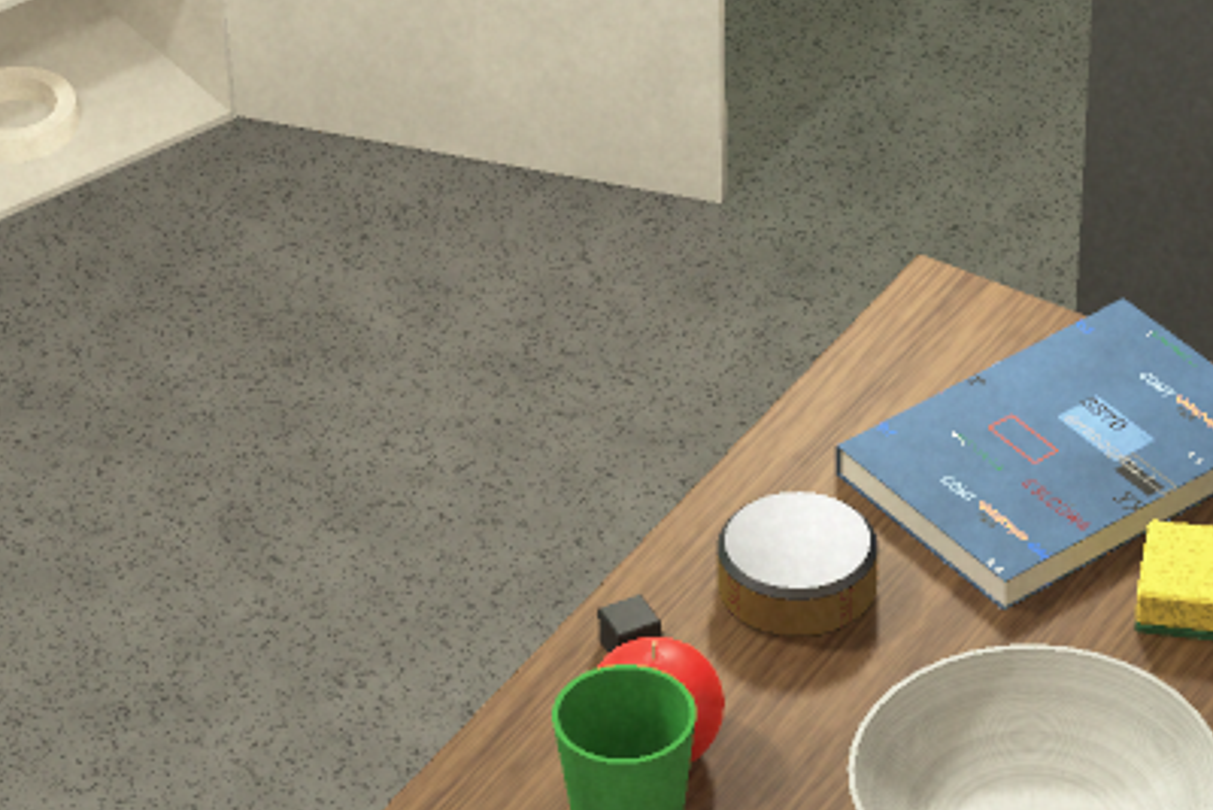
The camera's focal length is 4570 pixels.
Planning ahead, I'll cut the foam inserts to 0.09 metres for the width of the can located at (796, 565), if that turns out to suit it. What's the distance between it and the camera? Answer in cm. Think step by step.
True size ~ 8.1 cm
Endpoints: (720, 564), (874, 564)
Size in the image = 874 - 720 = 154 px
Depth = focal length * true size / size in the image = 4570 * 8.1 / 154 = 240.4 cm
